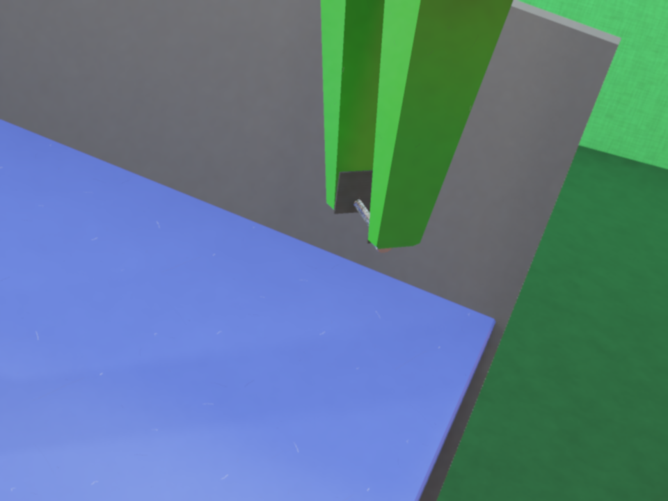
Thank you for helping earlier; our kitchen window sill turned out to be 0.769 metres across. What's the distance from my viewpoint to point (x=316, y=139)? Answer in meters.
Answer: 1.113 metres from the camera.
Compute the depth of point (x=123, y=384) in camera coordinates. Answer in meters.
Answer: Point (x=123, y=384) sits about 0.917 metres away.
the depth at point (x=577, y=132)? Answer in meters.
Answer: 1.038 metres from the camera.
